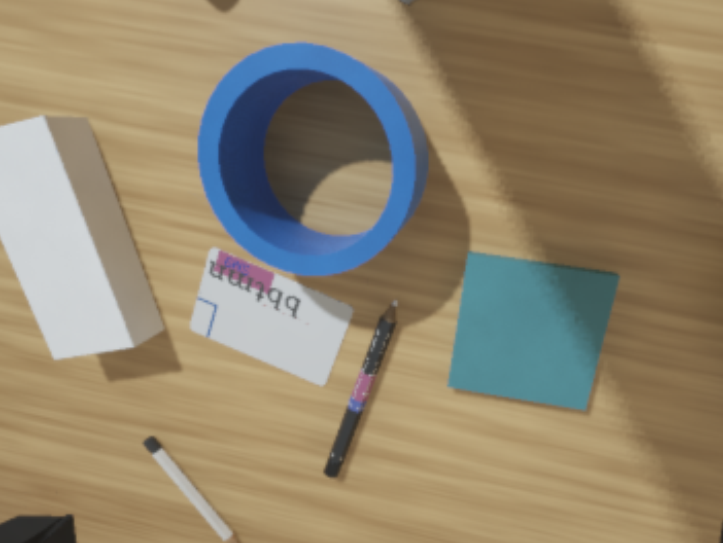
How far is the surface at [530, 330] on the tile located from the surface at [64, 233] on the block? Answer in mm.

approximately 243 mm

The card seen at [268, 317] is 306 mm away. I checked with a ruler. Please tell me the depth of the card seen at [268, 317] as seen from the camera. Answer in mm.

306 mm

